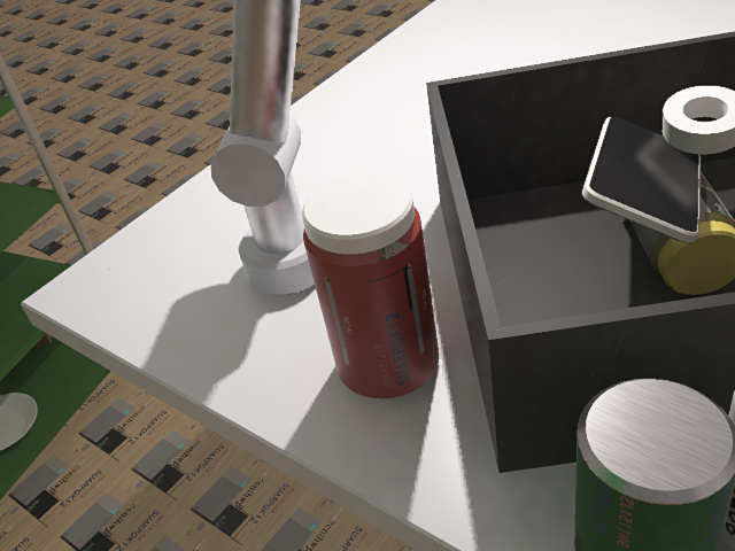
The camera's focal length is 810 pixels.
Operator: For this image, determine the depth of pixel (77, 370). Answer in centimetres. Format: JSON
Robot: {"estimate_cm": 159.3}
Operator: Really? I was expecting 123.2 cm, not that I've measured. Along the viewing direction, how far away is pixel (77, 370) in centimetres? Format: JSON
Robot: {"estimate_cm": 159.3}
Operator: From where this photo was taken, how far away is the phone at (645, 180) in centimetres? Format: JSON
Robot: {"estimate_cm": 54.6}
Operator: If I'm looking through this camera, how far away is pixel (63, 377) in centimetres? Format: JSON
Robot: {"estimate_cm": 158.4}
